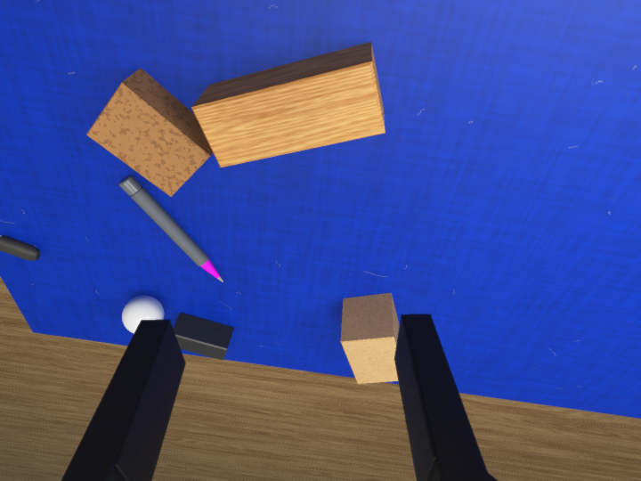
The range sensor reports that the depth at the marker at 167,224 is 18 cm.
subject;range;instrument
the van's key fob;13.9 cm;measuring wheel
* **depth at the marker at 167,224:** 18 cm
